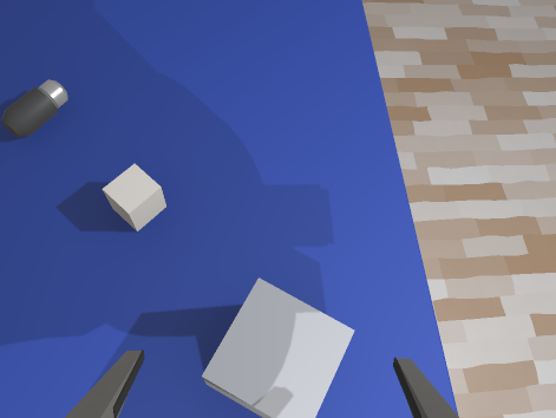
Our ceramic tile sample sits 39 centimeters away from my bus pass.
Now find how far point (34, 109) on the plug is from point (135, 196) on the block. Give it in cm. 10.1 centimeters
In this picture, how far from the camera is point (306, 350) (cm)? 21 centimeters
